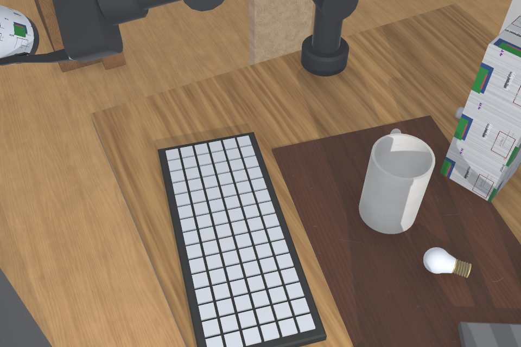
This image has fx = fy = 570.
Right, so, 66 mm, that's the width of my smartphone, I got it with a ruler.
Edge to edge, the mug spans 66 mm.
